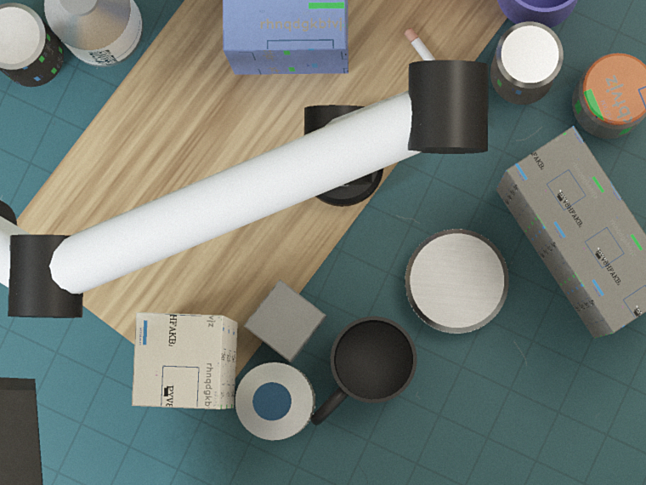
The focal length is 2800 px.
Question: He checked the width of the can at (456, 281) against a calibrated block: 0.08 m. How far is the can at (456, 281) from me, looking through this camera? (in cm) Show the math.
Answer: Actual size ≈ 8.0 cm (given)
Edge pixels: (405, 281), (508, 281)
Size in pixels = 508 - 405 = 103 px
Distance from the camera = focal length * actual size / size in pixels = 2800 * 8.0 / 103 = 217.5 cm
